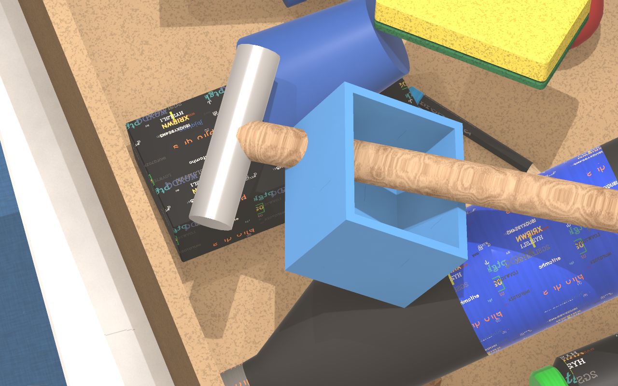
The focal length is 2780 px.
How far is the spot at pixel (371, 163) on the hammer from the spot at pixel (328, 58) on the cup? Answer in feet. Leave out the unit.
0.3
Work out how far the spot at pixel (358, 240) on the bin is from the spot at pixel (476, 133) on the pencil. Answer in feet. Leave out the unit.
0.9
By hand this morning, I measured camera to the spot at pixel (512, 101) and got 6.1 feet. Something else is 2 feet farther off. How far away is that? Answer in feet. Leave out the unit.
8.1
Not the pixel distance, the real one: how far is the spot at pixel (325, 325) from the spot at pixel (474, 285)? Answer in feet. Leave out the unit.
0.3
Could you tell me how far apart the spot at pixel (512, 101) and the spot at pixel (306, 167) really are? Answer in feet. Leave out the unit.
0.8
